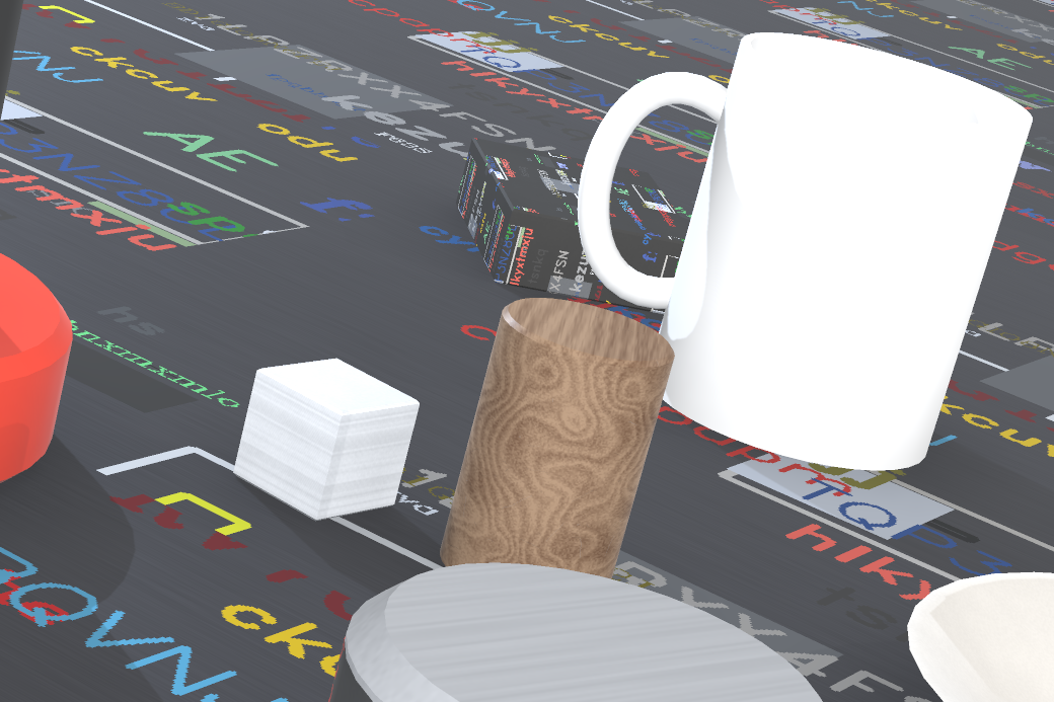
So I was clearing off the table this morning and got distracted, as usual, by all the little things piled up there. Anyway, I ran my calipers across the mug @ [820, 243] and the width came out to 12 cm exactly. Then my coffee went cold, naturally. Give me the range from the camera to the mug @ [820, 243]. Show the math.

Real span = 12.0 cm (from the question)
Opposite edges: (582, 173), (975, 298)
Span in the image = sqrt((975 - 582)^2 + (298 - 173)^2) = 412 px
Focal length ≈ 2840 px
Distance from the camera = focal length * real span / span in the image = 2840 * 12.0 / 412 = 82.7 cm
